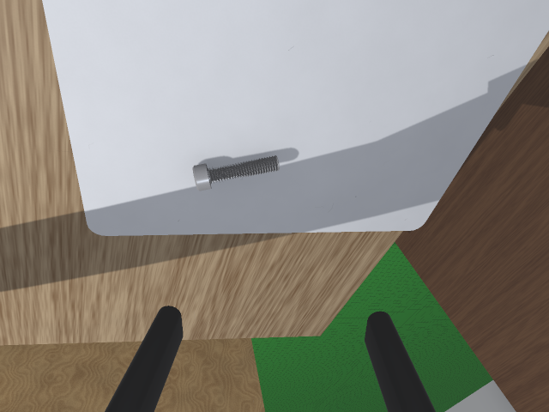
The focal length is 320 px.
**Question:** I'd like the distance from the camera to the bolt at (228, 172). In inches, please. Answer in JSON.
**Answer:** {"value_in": 9}

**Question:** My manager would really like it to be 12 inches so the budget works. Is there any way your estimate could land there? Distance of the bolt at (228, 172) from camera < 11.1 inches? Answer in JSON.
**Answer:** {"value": true}

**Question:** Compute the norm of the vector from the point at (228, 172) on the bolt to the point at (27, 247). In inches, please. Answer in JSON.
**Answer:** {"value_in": 6.6}

